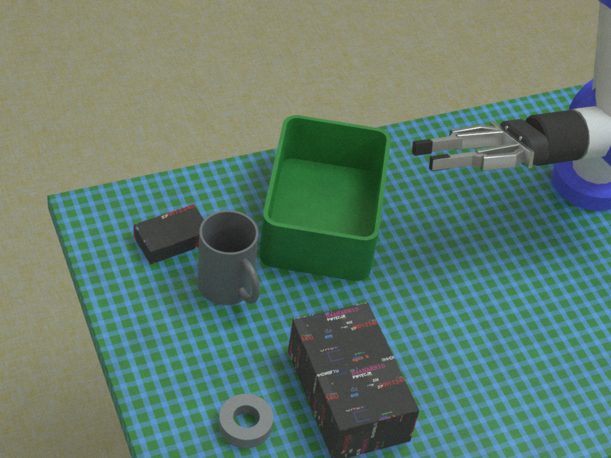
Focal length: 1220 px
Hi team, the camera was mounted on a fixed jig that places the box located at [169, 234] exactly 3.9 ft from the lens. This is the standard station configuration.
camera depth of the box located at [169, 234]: 3.9 ft.
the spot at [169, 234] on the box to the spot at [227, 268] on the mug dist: 0.3 ft.
